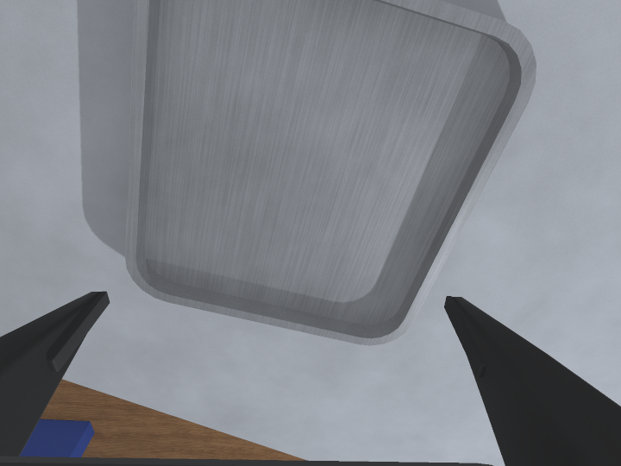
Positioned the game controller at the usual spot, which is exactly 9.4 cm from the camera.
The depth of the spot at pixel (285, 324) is 25.3 cm.
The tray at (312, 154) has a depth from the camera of 21.1 cm.
